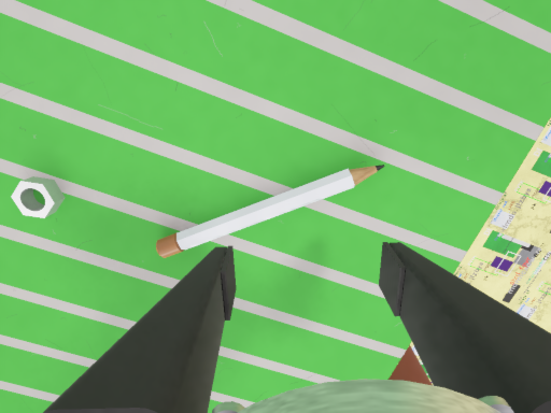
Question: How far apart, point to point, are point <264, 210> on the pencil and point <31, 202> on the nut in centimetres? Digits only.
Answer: 10.7

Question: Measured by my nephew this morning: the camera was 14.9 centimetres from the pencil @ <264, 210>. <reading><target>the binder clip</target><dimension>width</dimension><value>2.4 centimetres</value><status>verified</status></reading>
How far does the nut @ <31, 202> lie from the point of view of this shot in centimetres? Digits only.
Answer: 15.1

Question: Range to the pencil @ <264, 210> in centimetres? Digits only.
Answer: 14.9

